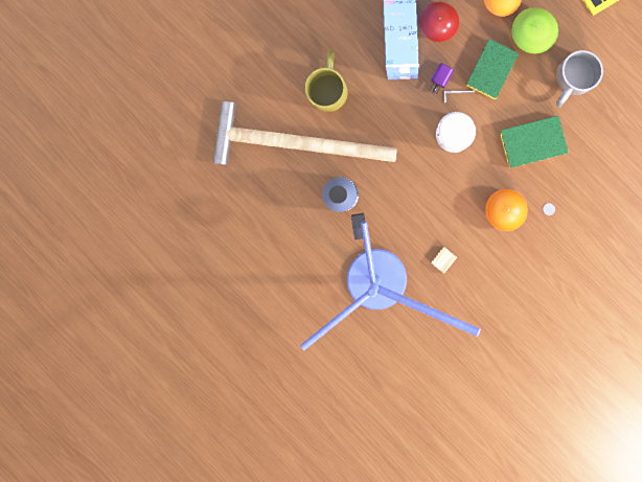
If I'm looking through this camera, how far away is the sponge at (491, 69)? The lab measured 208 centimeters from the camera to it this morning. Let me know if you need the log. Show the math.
Distance from the camera ≈ 208.0 cm (given)
There's nothing to calculate: the depth is 208.0 cm.
